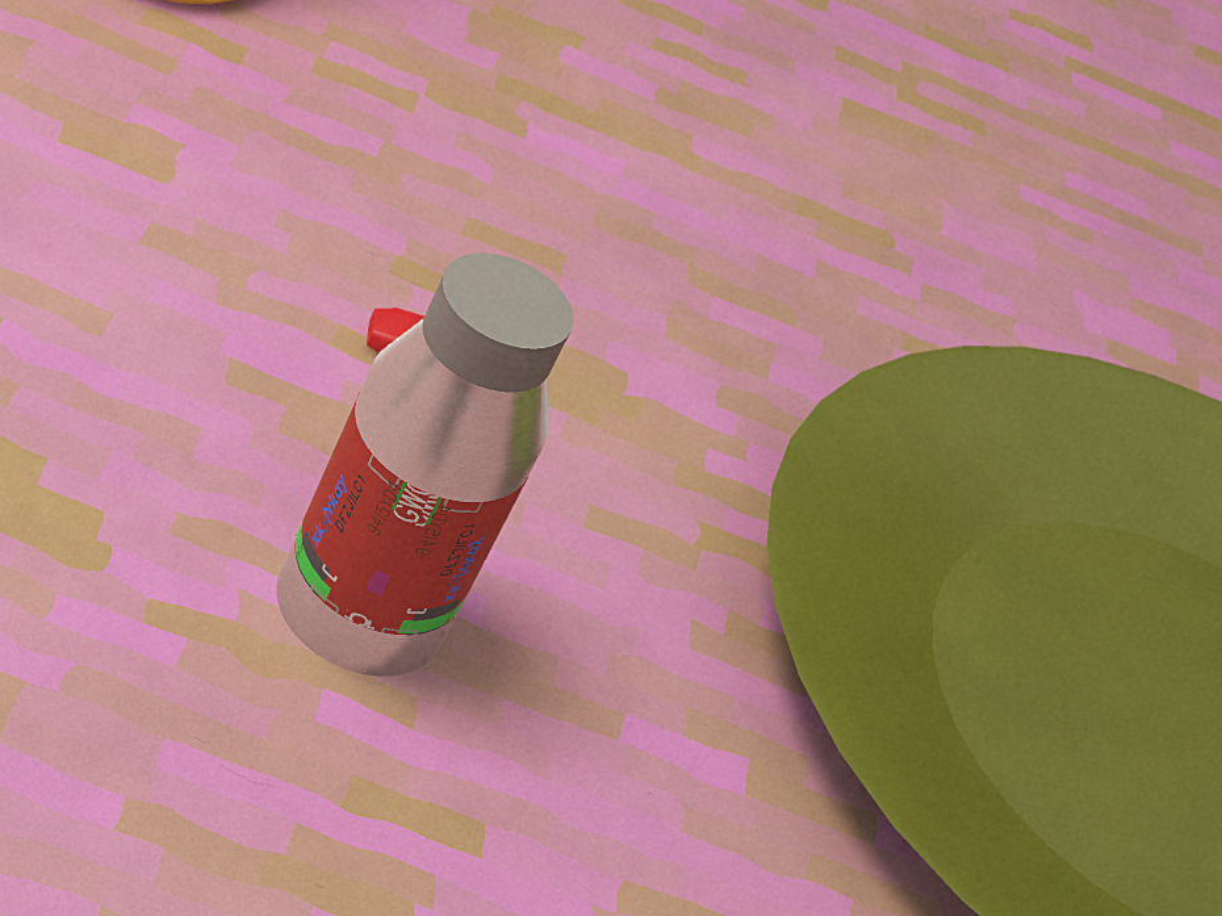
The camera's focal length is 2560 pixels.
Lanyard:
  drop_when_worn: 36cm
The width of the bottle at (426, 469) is 4.1cm.
